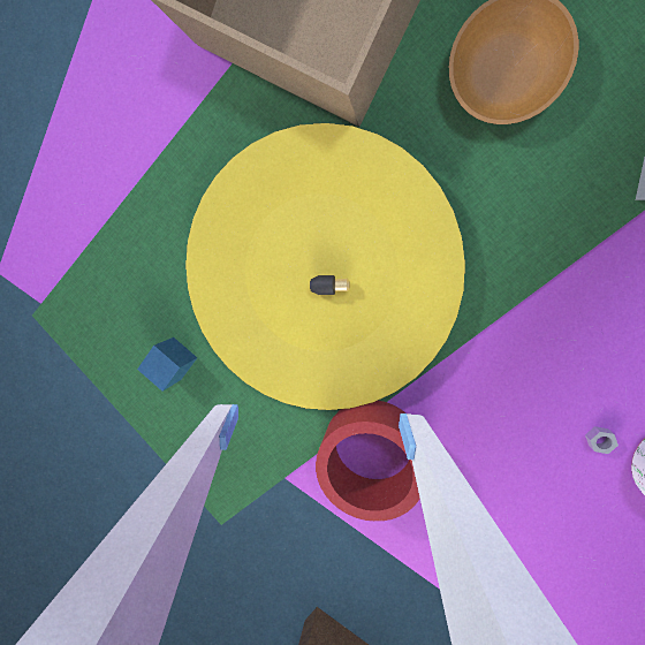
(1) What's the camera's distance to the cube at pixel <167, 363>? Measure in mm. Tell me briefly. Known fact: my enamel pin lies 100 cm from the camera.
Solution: Approximately 372 millimetres.
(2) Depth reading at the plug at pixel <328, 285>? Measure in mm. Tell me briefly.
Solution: 337 millimetres, roughly.
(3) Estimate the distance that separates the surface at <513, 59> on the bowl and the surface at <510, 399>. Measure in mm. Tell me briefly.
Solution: approx 279 millimetres
